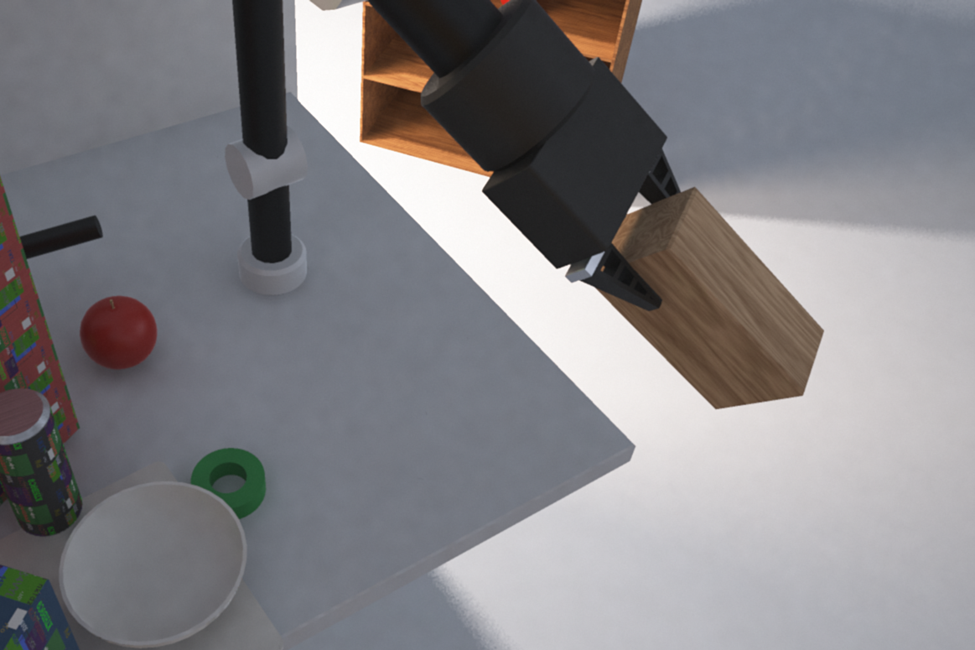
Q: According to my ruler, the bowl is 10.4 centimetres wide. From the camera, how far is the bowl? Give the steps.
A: Physical size = 10.4 cm (given)
Opposite edges: (88, 629), (219, 498)
Size in pixels = √((219 − 88)² + (629 − 498)²) = 185 px
Focal length ≈ 930 px
Depth = focal length × physical size ÷ size in pixels = 930 × 10.4 ÷ 185 = 52.3 cm
